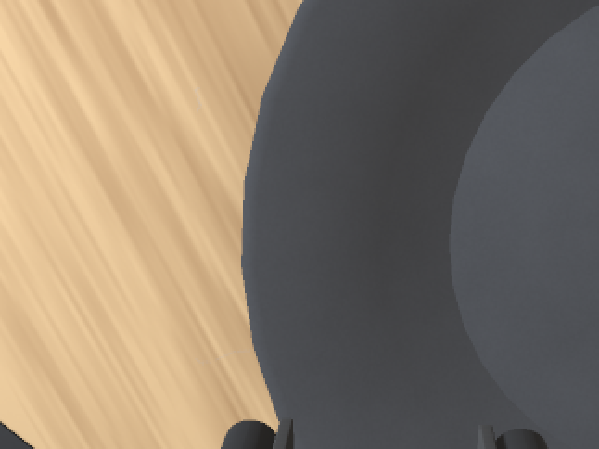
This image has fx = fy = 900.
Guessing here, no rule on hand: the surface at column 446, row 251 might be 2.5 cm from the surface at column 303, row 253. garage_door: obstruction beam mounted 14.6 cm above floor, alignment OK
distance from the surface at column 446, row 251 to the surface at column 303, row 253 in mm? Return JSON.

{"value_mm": 34}

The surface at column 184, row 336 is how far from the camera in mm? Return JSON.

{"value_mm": 218}

